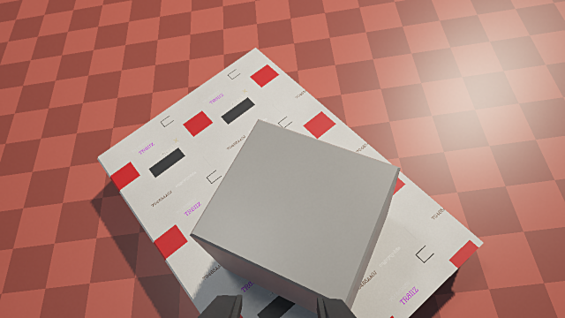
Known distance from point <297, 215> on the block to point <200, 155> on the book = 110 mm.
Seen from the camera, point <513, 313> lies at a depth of 213 mm.
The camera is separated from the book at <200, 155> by 254 mm.
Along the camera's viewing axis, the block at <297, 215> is 164 mm out.
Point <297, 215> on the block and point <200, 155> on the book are 110 mm apart.
